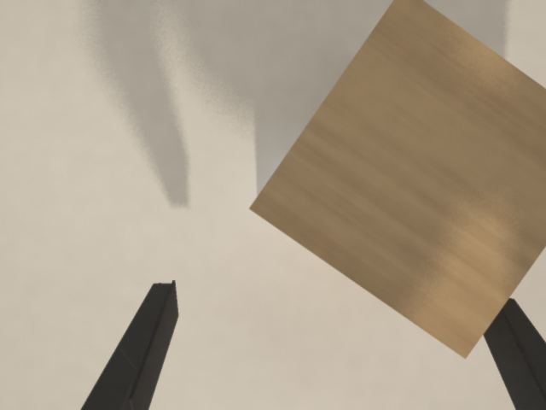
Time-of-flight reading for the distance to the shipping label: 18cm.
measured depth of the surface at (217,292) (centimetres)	15.8
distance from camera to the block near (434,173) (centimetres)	10.2
